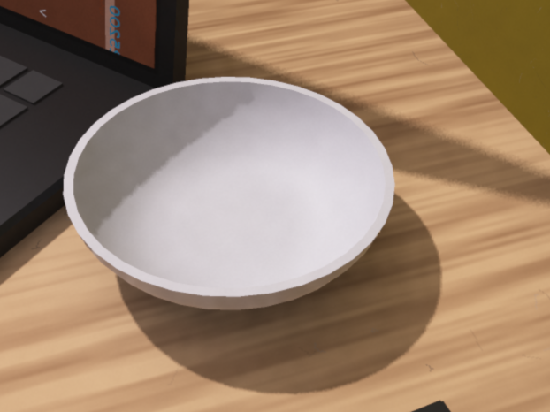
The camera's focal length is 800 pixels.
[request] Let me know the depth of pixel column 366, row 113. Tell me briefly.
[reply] Close to 327 mm.
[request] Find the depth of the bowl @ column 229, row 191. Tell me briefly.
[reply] Approximately 284 mm.
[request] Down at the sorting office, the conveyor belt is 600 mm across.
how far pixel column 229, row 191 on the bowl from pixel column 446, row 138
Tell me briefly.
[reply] approx 93 mm
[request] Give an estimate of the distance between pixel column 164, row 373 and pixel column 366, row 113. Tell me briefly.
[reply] It comes to 146 mm.
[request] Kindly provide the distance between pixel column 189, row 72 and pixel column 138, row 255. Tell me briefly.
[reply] Estimated: 115 mm.
